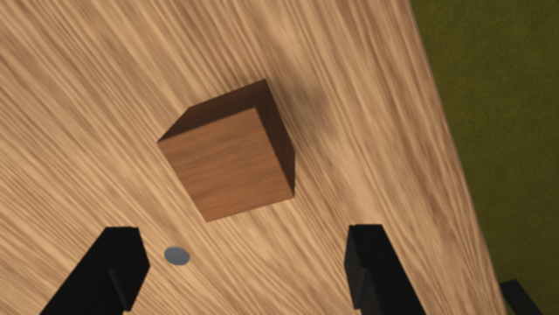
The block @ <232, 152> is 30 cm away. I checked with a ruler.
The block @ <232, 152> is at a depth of 30 cm.
